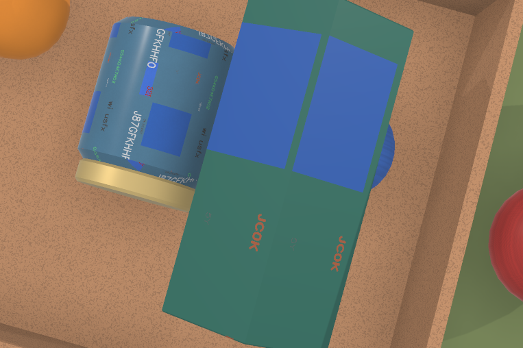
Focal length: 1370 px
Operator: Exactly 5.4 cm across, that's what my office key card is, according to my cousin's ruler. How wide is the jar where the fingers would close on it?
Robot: approximately 7.8 cm
